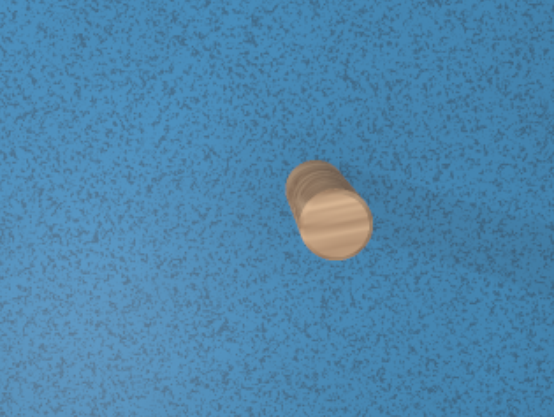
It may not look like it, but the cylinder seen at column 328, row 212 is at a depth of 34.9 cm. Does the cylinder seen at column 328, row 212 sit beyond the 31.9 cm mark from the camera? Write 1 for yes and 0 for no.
1
